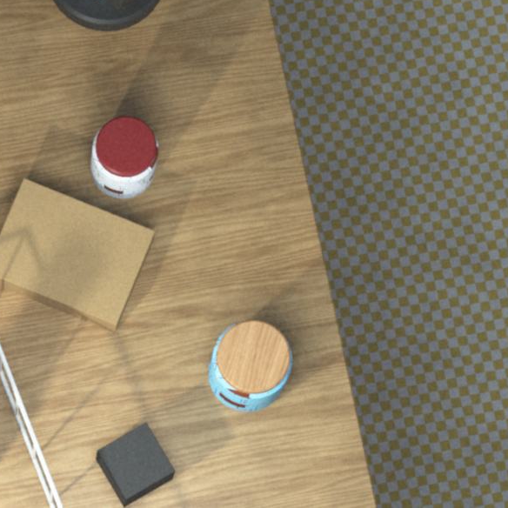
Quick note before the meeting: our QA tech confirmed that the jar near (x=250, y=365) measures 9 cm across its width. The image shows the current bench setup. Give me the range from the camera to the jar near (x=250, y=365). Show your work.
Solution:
Physical span = 9.0 cm (given)
Endpoints: (213, 351), (286, 380)
Span in the image = √((286 − 213)² + (380 − 351)²) = 79 px
Focal length ≈ 3380 px
Depth = focal length × physical span ÷ span in the image = 3380 × 9.0 ÷ 79 = 385.1 cm
